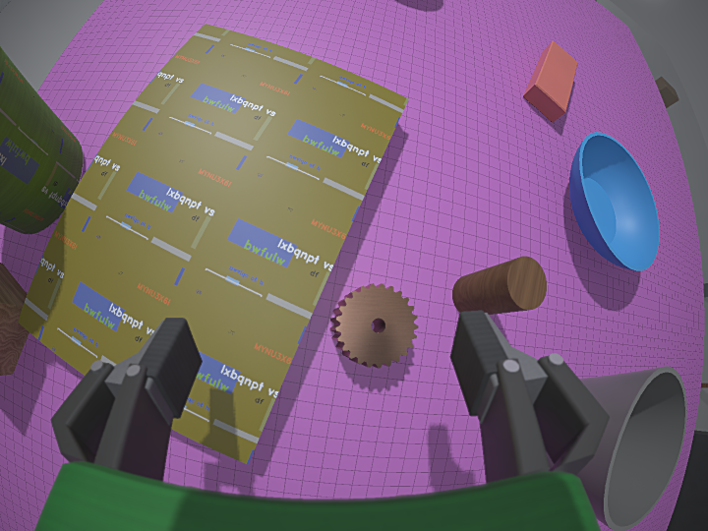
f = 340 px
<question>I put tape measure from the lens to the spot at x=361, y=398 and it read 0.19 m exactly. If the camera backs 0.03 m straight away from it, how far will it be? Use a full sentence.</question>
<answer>That would be 0.22 m.</answer>
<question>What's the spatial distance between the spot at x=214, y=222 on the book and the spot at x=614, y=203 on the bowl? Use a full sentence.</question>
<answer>A straight line from the spot at x=214, y=222 on the book to the spot at x=614, y=203 on the bowl would be 0.351 m long.</answer>
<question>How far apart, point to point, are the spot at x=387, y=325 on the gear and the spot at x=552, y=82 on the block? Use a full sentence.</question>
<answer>Between the spot at x=387, y=325 on the gear and the spot at x=552, y=82 on the block, the distance is 0.285 m.</answer>
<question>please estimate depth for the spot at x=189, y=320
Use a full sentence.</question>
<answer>Seen from the camera, the spot at x=189, y=320 lies at a depth of 0.157 m.</answer>
